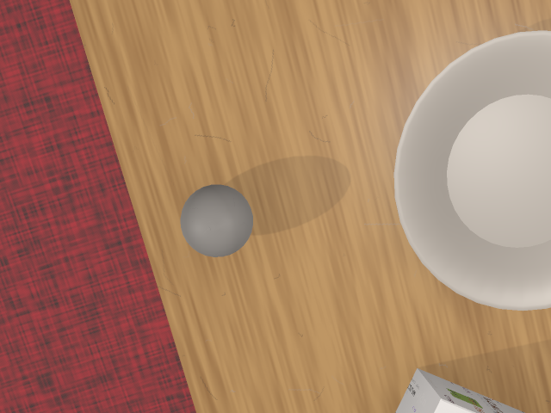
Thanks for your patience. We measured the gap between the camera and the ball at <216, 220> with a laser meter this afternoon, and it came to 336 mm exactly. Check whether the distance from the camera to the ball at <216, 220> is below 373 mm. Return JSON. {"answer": true}
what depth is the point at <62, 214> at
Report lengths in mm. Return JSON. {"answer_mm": 365}
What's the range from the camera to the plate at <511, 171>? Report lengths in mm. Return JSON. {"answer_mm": 380}
